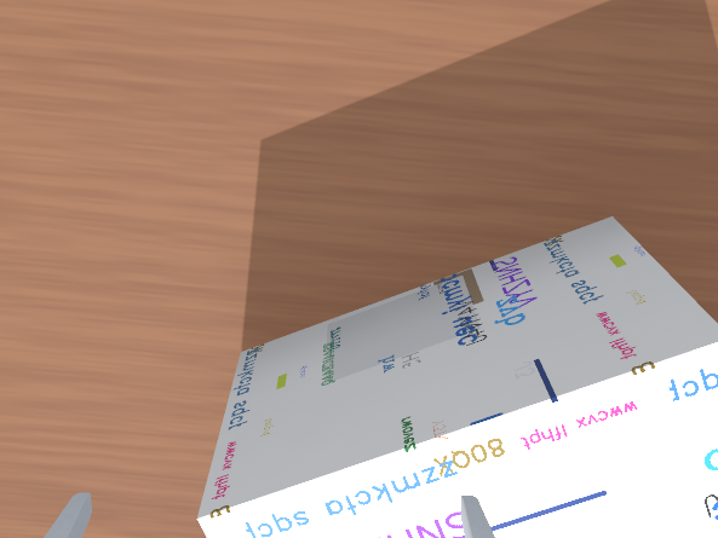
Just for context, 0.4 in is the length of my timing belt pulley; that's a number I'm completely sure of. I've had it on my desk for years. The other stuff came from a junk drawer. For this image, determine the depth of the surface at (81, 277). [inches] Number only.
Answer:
12
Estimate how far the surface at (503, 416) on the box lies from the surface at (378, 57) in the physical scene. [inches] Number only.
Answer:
4.9
